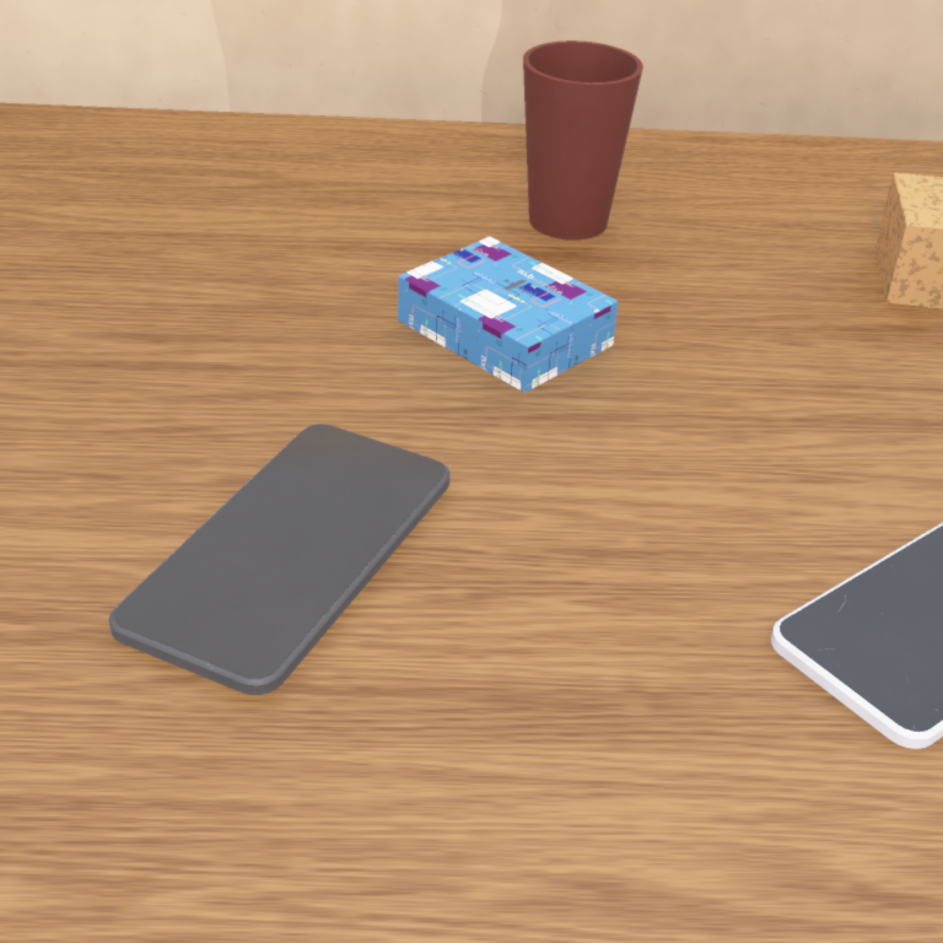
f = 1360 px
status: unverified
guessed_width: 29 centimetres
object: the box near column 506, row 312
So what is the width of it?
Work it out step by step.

Distance ≈ 69.3 cm
Edge pixels: (415, 269), (591, 357)
Size in the image = √((591 - 415)² + (357 - 269)²) = 197 px
Actual size = distance · size in the image / focal length = 69.3 · 197 / 1360 = 10.0 cm
